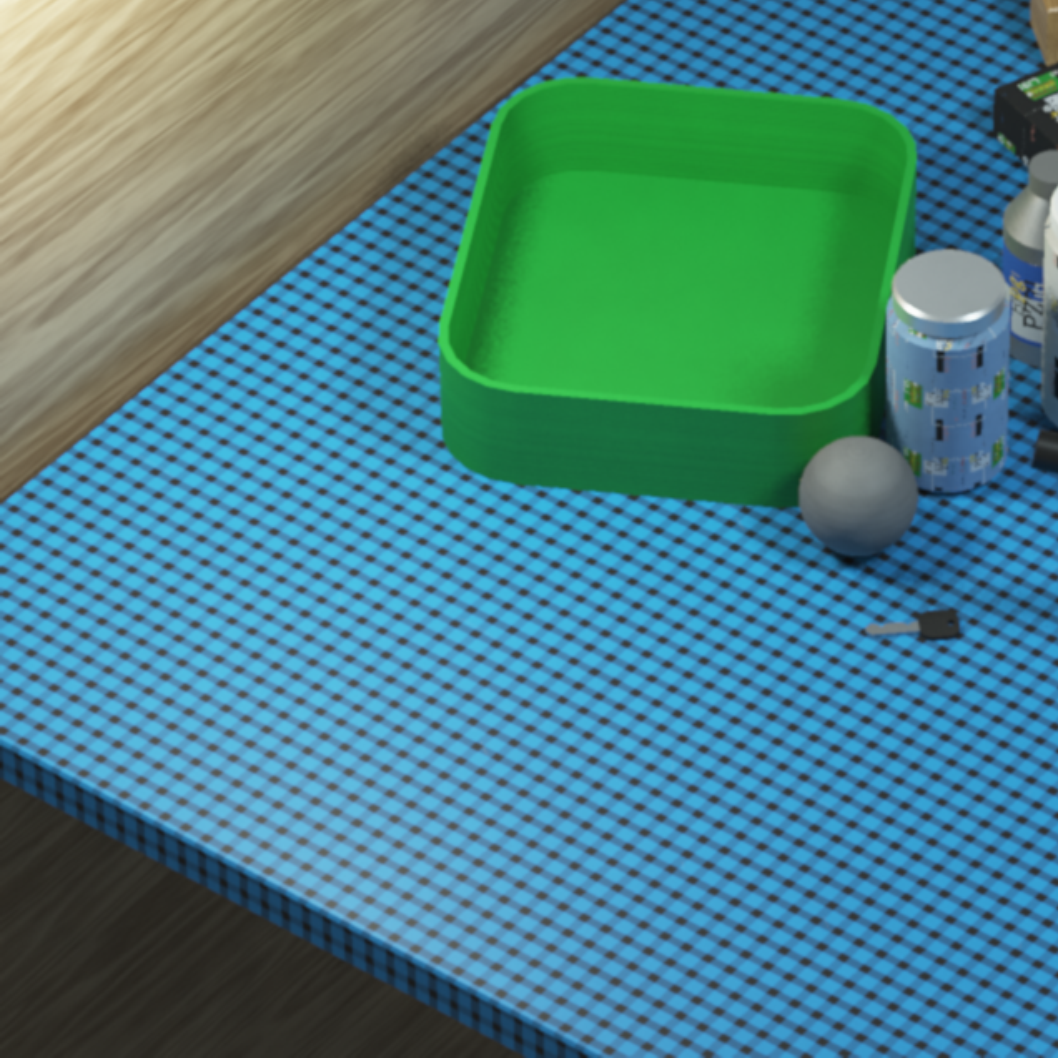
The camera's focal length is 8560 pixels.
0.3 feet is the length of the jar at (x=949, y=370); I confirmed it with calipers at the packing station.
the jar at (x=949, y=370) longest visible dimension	0.3 feet.
